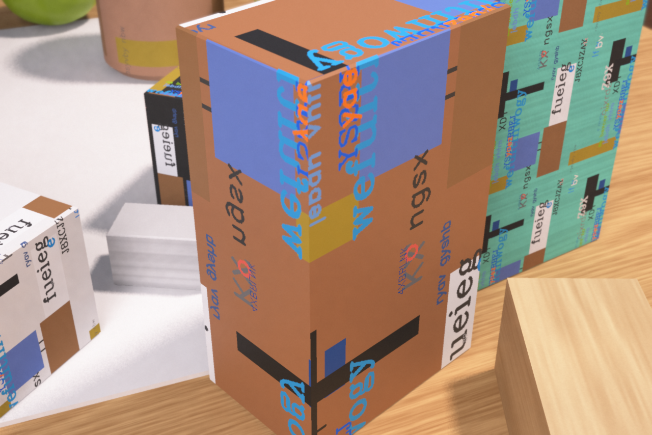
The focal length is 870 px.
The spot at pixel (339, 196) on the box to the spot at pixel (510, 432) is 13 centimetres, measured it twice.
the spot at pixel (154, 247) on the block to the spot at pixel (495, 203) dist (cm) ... 16
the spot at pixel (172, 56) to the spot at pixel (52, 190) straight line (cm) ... 16
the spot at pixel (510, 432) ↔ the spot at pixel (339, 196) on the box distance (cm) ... 13
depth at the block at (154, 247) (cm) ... 40
